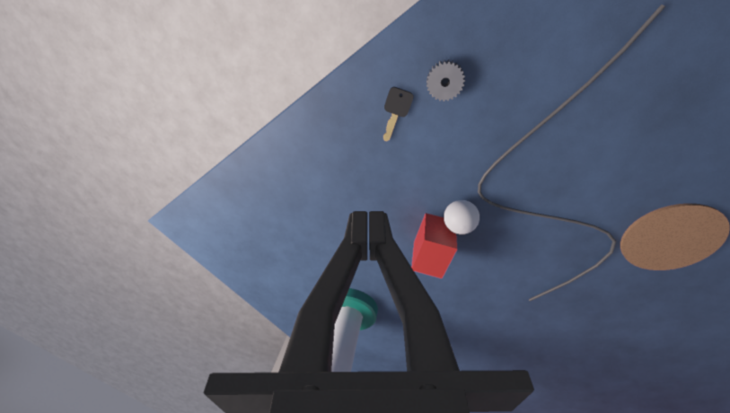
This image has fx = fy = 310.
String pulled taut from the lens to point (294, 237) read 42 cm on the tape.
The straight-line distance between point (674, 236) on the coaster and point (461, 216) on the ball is 21.8 cm.
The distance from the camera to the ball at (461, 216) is 31 cm.
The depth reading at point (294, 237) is 42 cm.
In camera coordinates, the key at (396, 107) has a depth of 28.9 cm.
